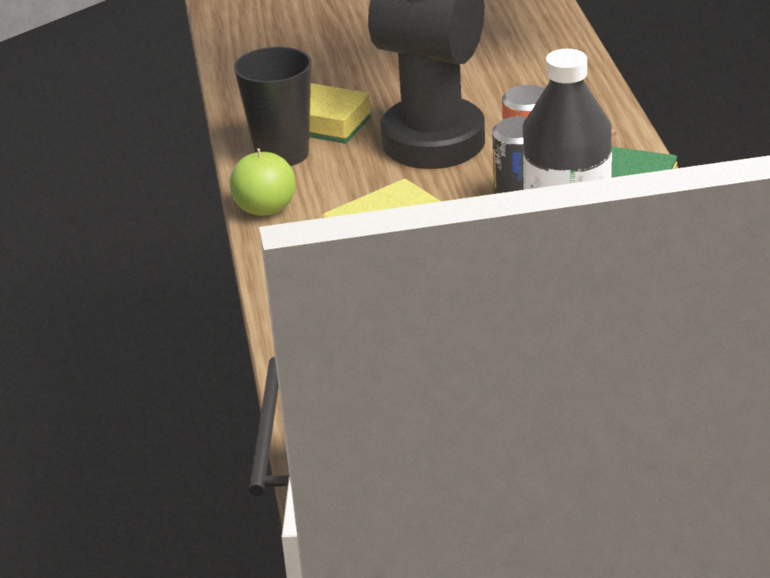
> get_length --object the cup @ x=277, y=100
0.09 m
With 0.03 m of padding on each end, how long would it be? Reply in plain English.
It works out to 0.15 m.
